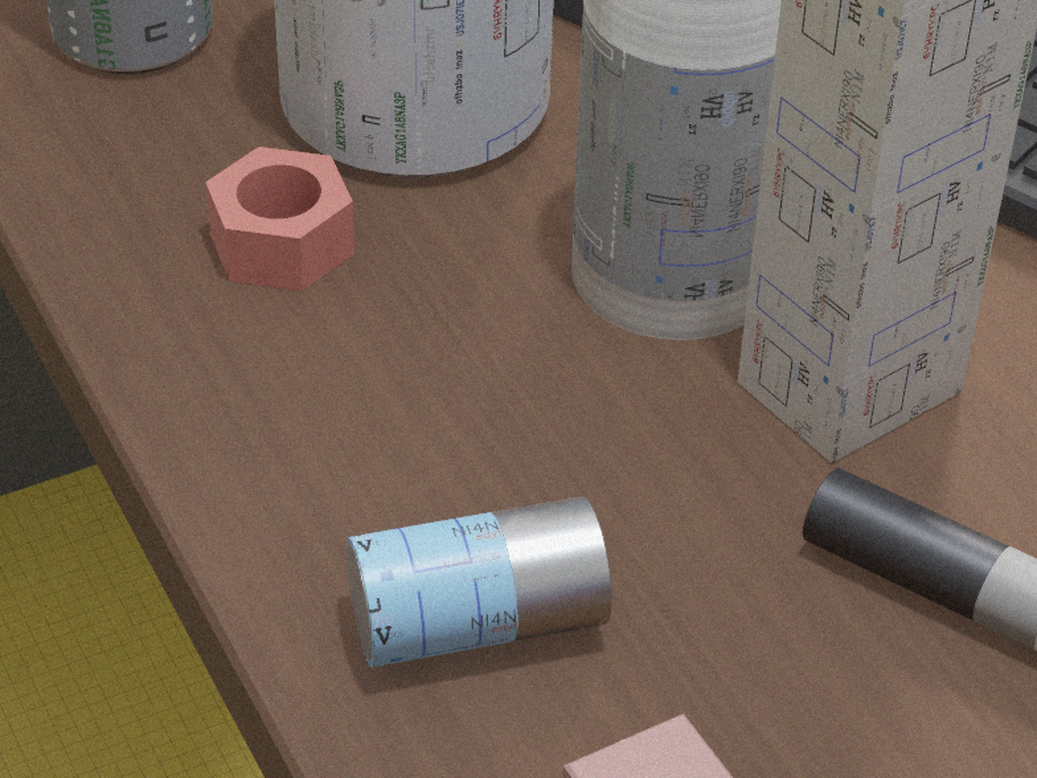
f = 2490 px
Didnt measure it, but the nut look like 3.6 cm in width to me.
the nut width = 4.2 cm.
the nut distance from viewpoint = 74.9 cm.
